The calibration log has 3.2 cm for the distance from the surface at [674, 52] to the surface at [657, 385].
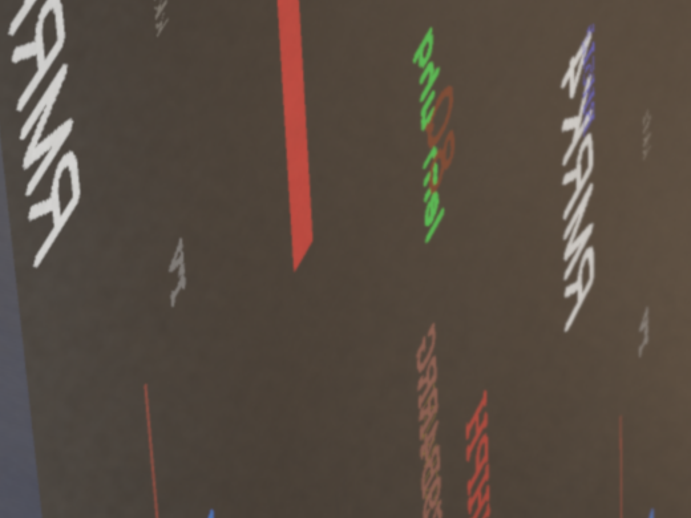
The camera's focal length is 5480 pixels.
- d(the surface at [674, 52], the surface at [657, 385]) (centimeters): 3.2
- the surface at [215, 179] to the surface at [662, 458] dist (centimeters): 12.6
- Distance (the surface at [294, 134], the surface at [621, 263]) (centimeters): 8.5
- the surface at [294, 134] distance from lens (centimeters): 32.6
